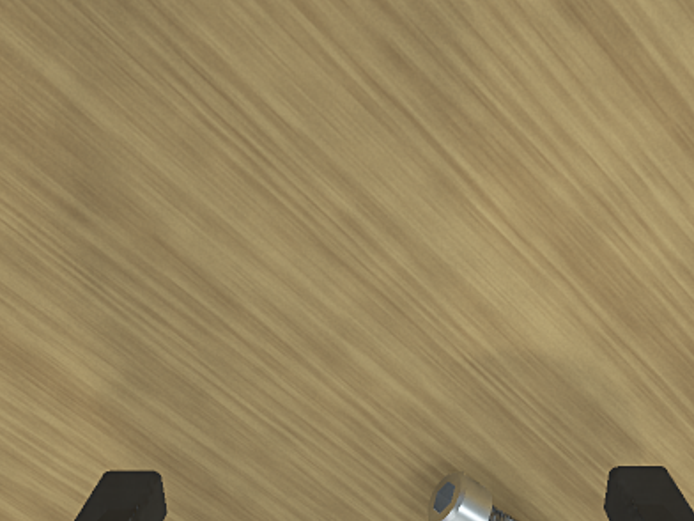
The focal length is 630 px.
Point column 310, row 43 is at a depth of 16 cm.
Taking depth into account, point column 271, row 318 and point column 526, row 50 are 10 cm apart.
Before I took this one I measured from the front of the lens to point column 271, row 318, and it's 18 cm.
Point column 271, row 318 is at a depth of 18 cm.
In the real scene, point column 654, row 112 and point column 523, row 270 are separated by 5 cm, point to point.
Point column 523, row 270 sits 17 cm from the camera.
